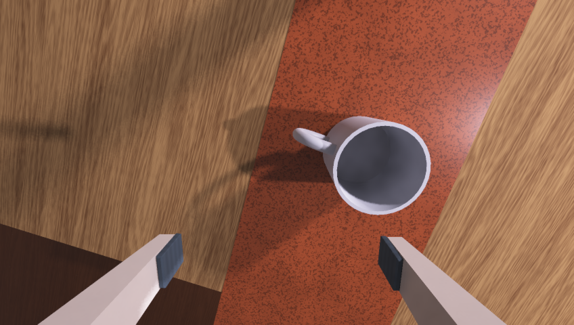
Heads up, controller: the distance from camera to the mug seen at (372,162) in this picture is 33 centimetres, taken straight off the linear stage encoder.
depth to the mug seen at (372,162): 33 centimetres
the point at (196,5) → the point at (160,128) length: 16 centimetres
